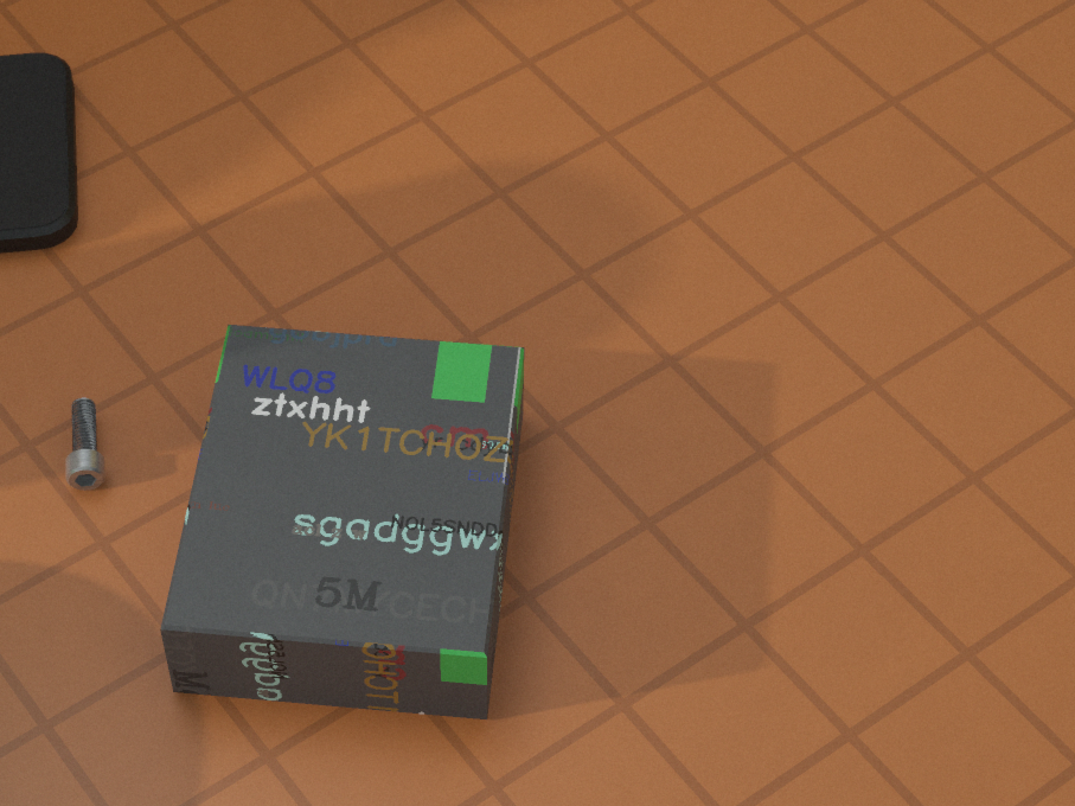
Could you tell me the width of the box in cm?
Around 7.3 cm, I'd say.
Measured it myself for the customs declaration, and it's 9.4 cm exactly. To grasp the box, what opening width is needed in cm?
9.4 cm wide.
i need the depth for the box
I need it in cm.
66.5 cm from the camera.
